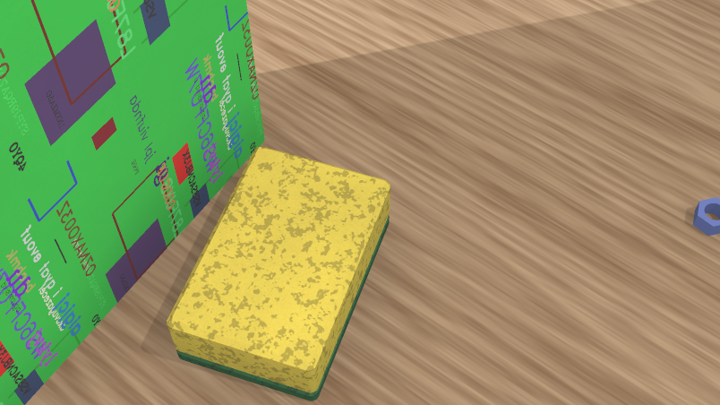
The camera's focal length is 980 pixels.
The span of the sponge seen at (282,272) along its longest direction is 88 millimetres.
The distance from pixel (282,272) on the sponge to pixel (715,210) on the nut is 178 millimetres.
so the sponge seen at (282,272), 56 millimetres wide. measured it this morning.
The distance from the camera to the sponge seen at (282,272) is 330 millimetres.
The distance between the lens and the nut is 367 millimetres.
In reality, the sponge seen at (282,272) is 56 millimetres wide.
